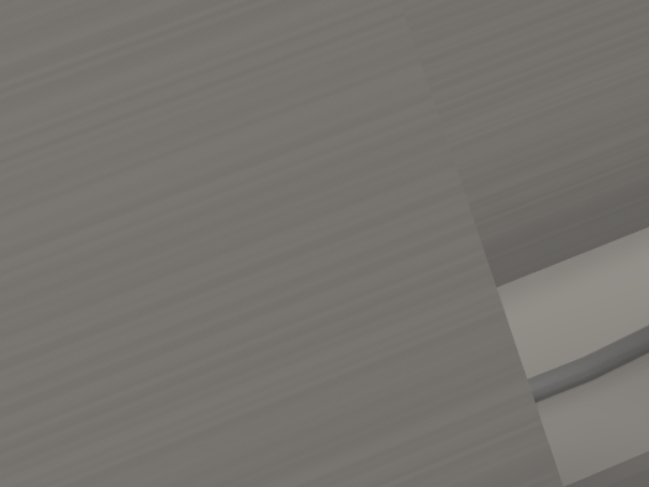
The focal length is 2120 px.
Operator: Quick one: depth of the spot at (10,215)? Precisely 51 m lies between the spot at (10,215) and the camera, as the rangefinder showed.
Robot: 51 m can't be right. It looks like about 0.39 m.
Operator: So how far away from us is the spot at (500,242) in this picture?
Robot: About 0.618 m from the camera.
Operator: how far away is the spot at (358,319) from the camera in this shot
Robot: Depth: 0.406 m.
